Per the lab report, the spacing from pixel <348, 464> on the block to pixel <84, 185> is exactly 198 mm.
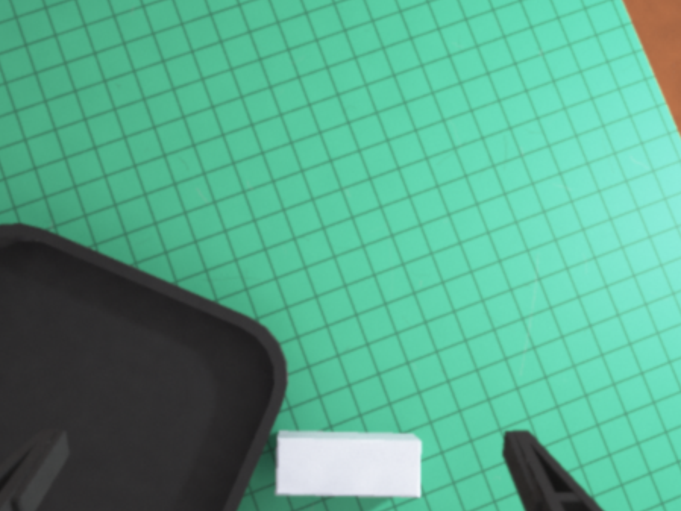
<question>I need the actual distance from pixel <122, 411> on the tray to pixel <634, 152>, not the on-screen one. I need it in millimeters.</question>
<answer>307 mm</answer>
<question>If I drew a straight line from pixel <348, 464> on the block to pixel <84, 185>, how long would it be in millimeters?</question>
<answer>198 mm</answer>
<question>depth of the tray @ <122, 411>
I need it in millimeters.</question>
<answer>328 mm</answer>
